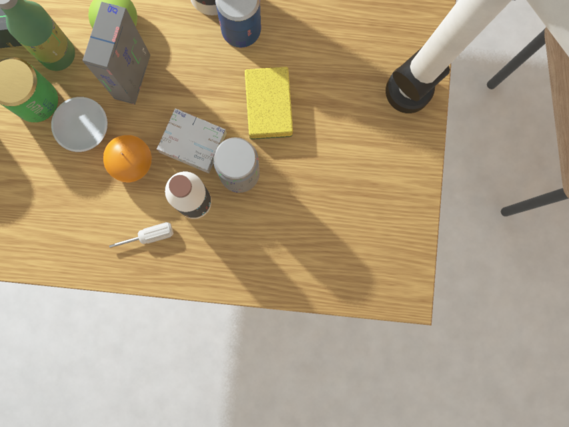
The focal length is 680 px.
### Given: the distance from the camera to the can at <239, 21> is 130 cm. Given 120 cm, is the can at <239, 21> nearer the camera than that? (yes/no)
no

